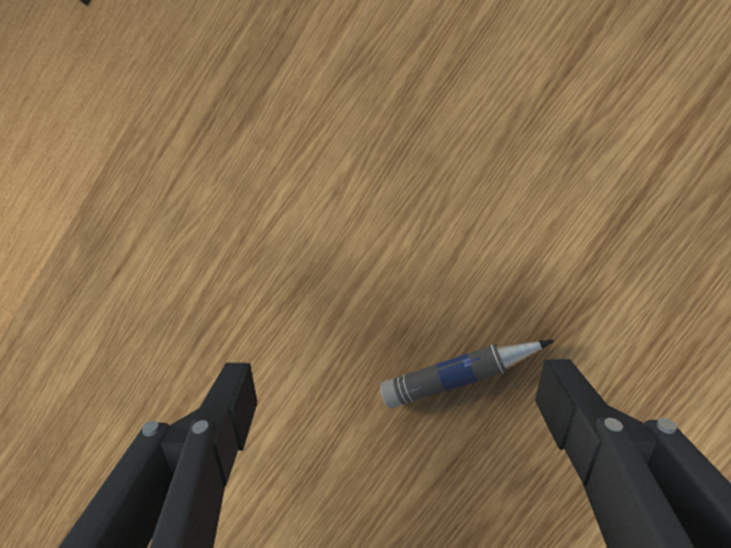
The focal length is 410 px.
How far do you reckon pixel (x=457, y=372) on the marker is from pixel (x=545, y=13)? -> 25.7 cm.
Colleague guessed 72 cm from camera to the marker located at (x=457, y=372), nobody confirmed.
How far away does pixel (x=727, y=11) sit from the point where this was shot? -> 25.6 cm.
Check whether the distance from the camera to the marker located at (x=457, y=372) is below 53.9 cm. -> Yes.
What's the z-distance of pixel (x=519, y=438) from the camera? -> 25.9 cm.
